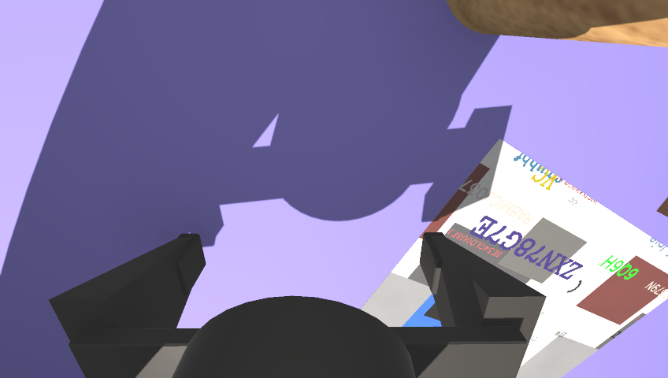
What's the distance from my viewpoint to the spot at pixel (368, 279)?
7.1 inches
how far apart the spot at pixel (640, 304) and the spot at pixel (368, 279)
8.3 inches
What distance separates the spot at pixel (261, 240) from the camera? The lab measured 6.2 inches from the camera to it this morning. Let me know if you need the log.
6.2 inches
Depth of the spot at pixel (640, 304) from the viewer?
8.9 inches
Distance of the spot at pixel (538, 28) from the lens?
3.3 inches
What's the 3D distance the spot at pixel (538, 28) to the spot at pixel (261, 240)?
5.4 inches
